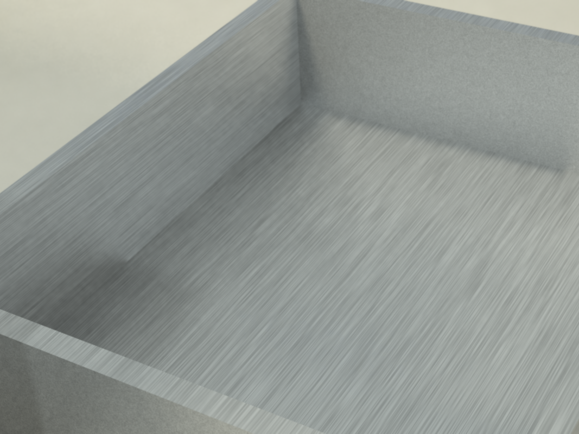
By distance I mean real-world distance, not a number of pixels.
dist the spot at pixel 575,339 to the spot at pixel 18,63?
Around 297 millimeters

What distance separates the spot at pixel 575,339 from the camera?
Around 374 millimeters

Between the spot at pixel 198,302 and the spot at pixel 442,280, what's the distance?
Around 82 millimeters

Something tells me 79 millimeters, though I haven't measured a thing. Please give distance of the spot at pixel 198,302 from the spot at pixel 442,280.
Around 82 millimeters

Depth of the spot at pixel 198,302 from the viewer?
Around 398 millimeters

